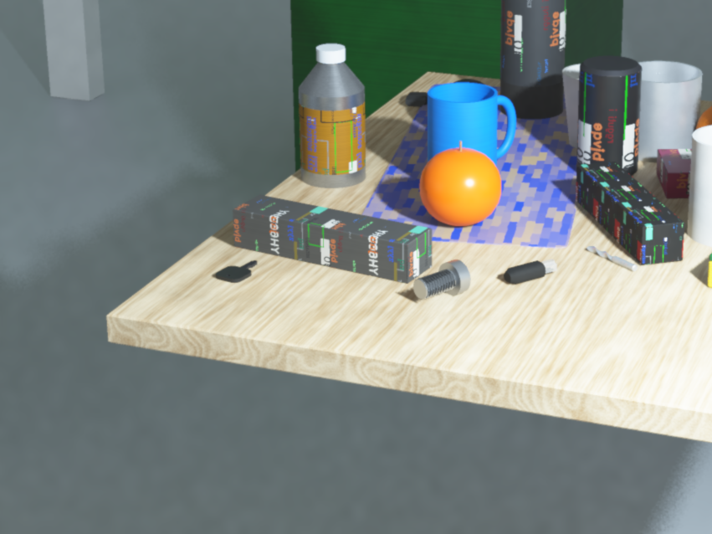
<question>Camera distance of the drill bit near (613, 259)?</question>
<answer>About 171 cm</answer>
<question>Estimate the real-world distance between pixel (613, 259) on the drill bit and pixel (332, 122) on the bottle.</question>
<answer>About 35 cm</answer>
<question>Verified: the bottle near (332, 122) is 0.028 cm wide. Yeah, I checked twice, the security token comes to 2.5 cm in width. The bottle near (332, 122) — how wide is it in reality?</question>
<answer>About 7 cm, going by the photo. Is 0.028 cm a typo?</answer>
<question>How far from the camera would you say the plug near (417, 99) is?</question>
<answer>About 217 cm</answer>
